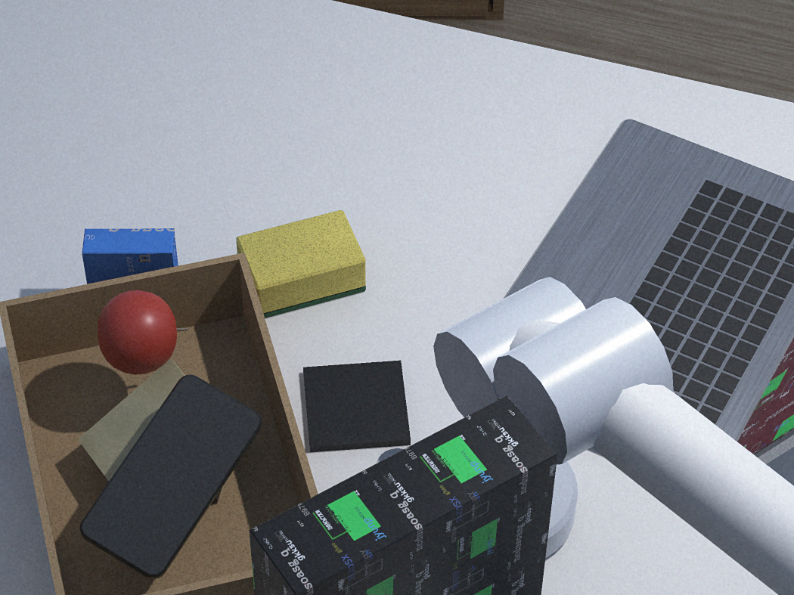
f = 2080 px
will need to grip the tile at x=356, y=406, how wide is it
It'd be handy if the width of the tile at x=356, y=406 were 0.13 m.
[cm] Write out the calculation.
Distance from the camera: about 166.2 cm
Edges: (306, 409), (405, 402)
Size in the image = sqrt((405 - 306)^2 + (409 - 402)^2) = 99 px
Real size = distance from the camera * size in the image / focal length = 166.2 * 99 / 2080 = 7.9 cm
